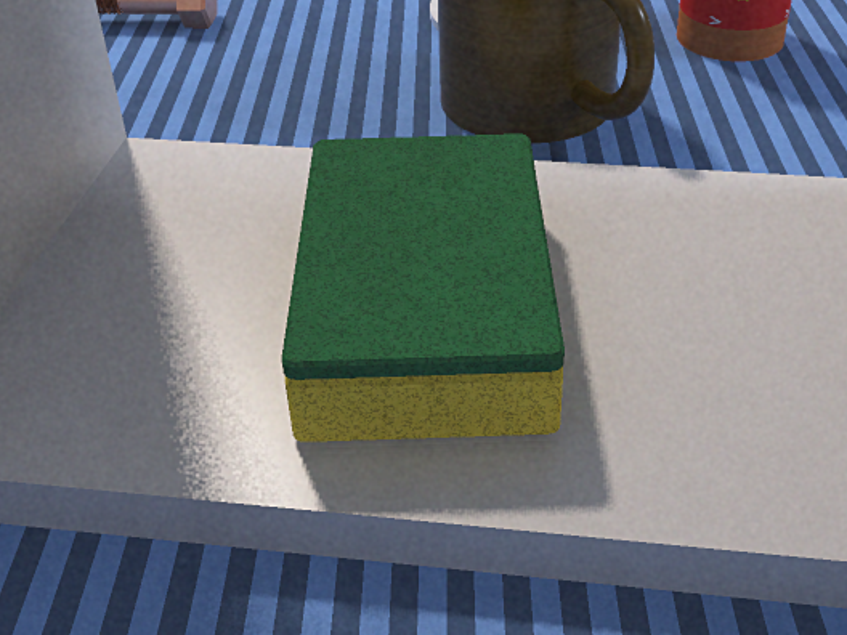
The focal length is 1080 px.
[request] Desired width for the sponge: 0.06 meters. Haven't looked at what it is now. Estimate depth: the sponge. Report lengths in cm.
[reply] 27.6
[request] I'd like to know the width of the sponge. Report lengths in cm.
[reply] 6.7
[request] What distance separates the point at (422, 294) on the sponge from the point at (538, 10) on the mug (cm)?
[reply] 15.5
